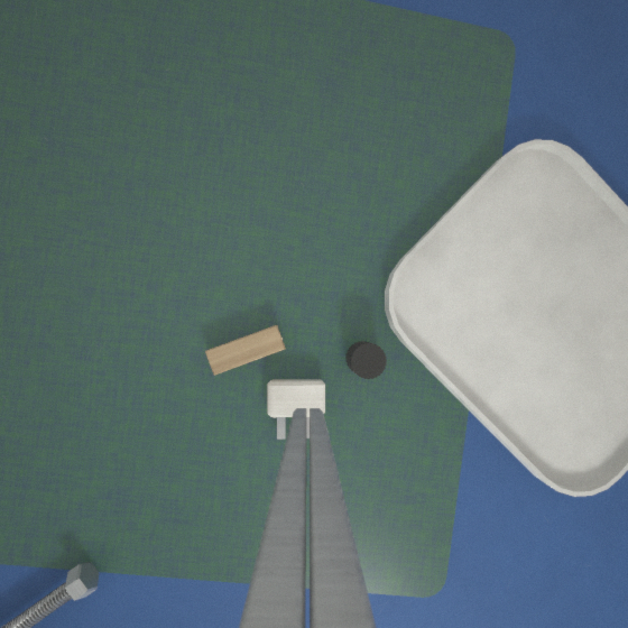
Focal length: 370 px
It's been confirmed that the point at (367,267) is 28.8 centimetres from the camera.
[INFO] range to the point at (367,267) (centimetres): 28.8
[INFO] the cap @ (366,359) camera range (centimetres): 26.4
